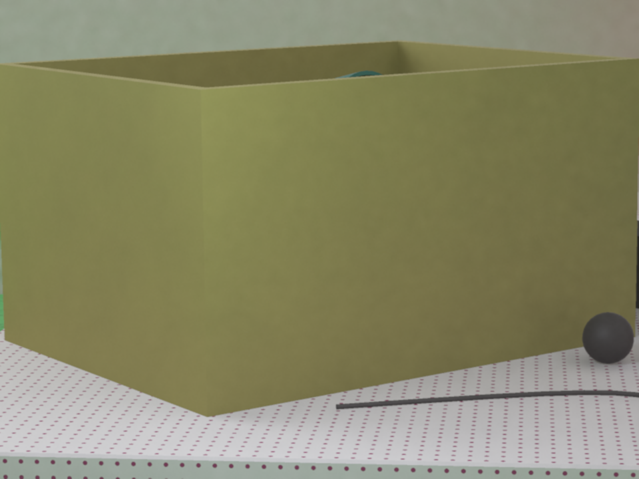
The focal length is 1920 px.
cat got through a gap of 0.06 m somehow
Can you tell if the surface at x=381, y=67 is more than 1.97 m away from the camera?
nope
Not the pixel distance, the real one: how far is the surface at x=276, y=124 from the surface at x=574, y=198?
0.28 m
